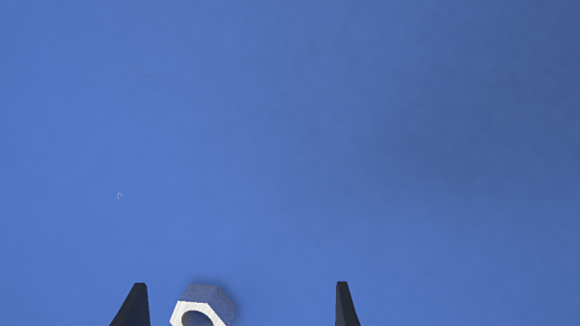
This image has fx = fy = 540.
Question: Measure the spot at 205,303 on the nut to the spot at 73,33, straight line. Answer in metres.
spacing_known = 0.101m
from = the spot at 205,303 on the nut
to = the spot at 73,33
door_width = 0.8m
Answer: 0.101

